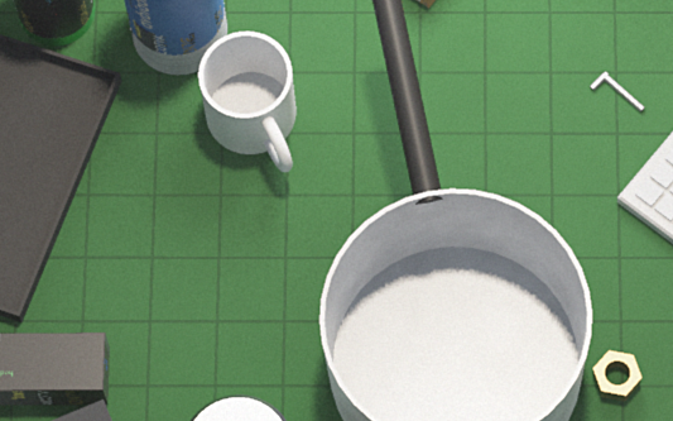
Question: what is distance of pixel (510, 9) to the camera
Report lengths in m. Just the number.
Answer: 2.69

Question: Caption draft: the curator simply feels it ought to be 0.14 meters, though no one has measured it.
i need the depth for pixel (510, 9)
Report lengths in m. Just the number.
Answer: 2.69

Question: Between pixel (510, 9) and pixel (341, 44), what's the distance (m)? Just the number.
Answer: 0.14

